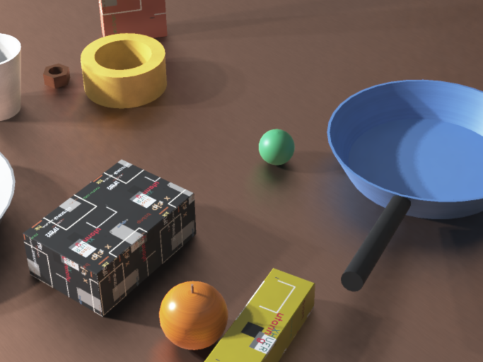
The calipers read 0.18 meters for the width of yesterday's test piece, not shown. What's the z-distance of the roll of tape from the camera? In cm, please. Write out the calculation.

Actual span ~ 10.9 cm
Edge pixels: (83, 75), (166, 66)
Apparent span = sqrt((166 - 83)**2 + (75 - 66)**2) = 83 px
Focal length ~ 990 px
Depth = focal length * actual span / apparent span = 990 * 10.9 / 83 = 130.0 cm
